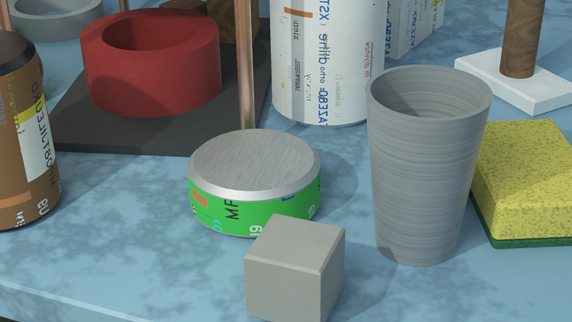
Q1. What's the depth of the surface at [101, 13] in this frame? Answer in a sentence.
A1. The camera sees the surface at [101, 13] at a depth of 79.5 cm.

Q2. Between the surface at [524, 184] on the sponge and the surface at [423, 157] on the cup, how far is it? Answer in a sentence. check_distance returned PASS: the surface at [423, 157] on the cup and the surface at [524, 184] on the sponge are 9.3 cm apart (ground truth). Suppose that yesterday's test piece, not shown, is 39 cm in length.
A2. In the real scene, the surface at [423, 157] on the cup and the surface at [524, 184] on the sponge are separated by 9.3 cm, point to point.

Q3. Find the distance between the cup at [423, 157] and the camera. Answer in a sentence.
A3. The distance from the camera to the cup at [423, 157] is 40.7 cm.

